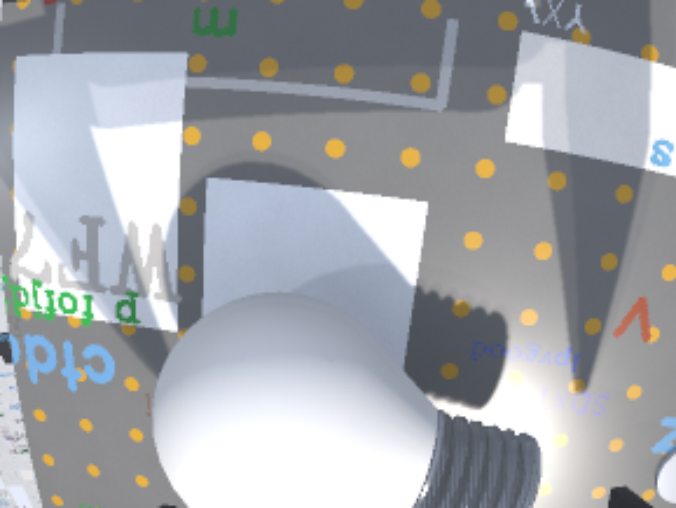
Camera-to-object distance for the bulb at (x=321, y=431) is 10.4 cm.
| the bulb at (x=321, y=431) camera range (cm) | 10.4 |
